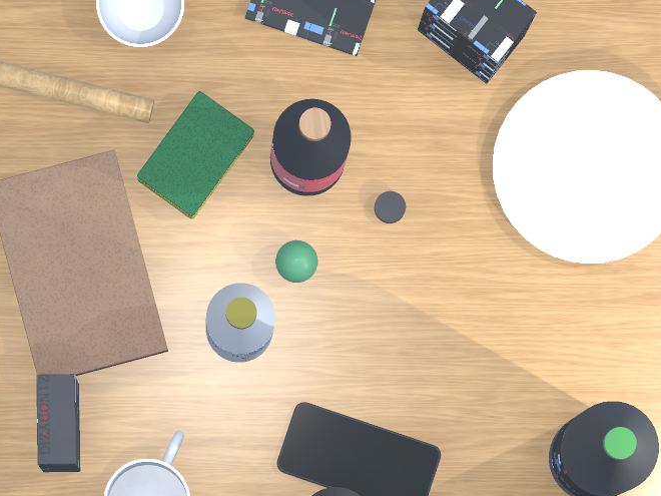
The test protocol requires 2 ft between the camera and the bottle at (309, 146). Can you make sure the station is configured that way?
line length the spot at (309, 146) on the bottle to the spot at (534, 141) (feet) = 1
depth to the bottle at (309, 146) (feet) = 14
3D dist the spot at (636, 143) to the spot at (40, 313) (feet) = 2
